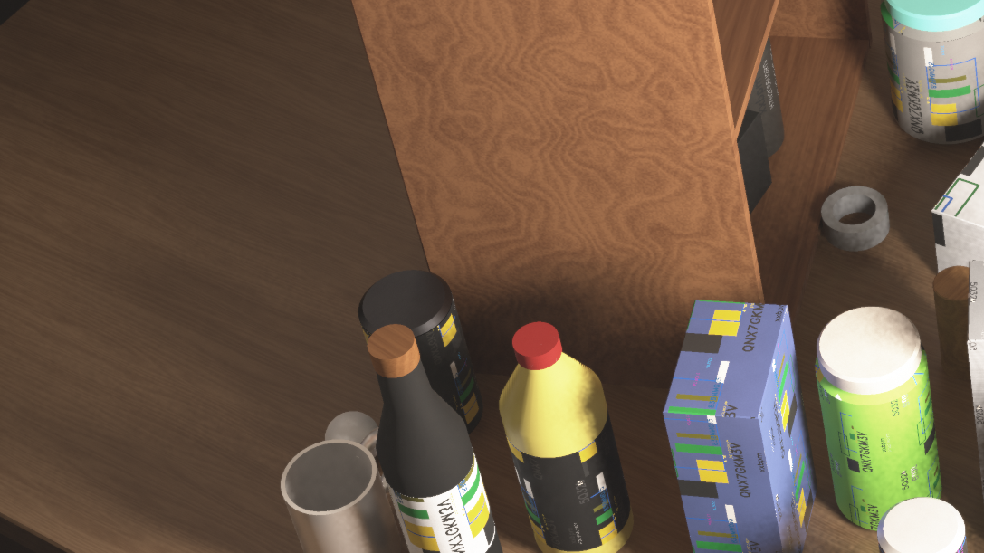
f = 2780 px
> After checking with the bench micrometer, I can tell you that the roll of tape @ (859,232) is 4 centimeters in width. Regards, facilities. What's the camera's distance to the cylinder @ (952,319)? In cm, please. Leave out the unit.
159
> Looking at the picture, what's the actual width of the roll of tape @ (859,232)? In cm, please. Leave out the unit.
4
